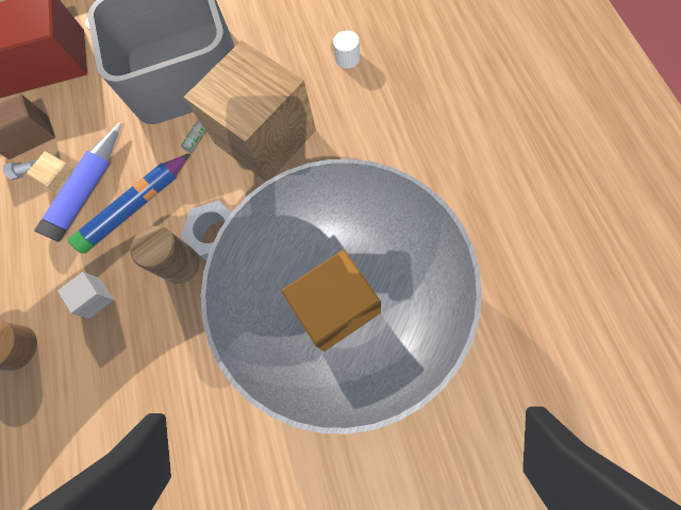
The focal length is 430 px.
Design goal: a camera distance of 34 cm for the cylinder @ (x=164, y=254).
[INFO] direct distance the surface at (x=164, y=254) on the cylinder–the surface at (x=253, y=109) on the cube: 12 cm
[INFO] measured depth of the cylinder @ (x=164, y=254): 29 cm
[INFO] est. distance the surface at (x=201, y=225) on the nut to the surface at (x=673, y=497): 36 cm
